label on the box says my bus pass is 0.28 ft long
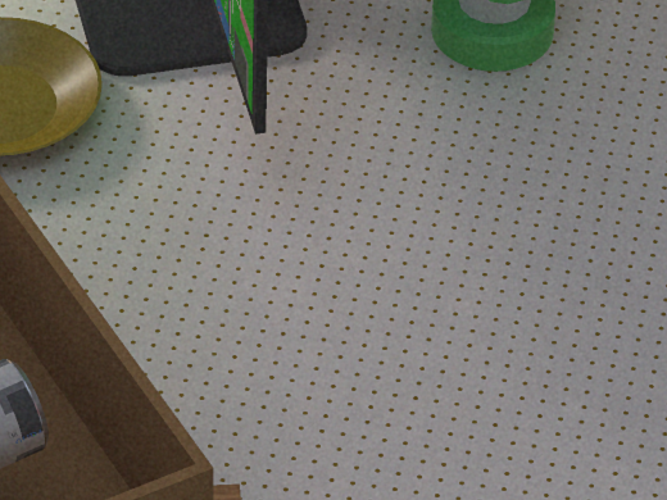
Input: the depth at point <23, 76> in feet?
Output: I'd estimate 10.1 ft.
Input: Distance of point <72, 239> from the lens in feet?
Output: The camera is 9.7 ft from point <72, 239>.
